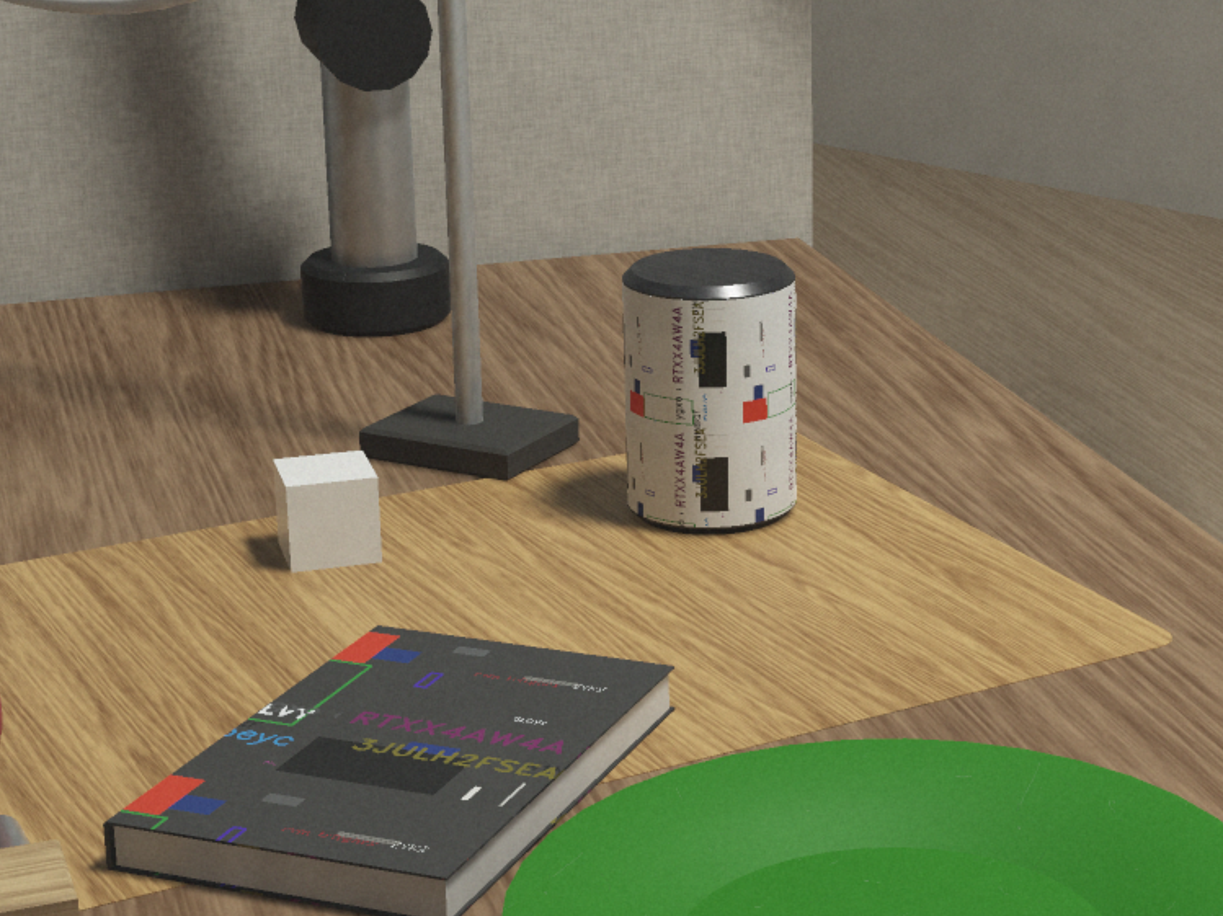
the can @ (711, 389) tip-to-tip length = 12.3 cm
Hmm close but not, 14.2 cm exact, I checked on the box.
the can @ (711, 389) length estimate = 14.2 cm
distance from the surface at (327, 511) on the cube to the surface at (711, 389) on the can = 19.1 cm
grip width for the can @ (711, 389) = 8.3 cm
